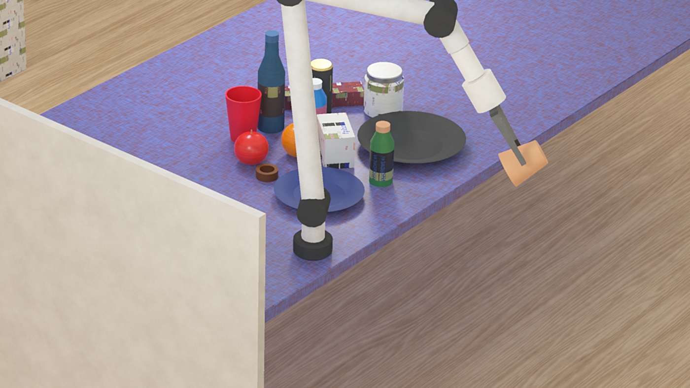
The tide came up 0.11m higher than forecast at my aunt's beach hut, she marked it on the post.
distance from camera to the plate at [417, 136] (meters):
5.27
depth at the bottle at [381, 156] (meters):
5.04
